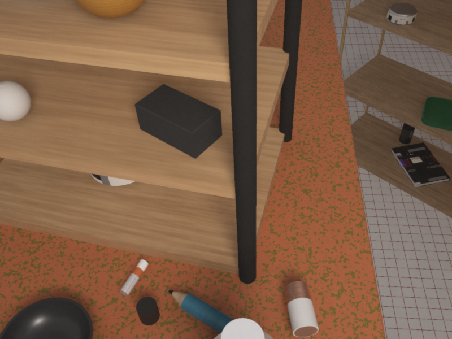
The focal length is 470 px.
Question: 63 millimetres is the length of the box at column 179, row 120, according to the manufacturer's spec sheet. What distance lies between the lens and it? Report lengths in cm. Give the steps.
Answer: True span ≈ 6.3 cm (as stated)
Edge pixels: (141, 99), (216, 139)
Apparent span = √((216 − 141)² + (139 − 99)²) = 85 px
Depth = focal length × true span / apparent span = 470 × 6.3 / 85 = 34.8 cm
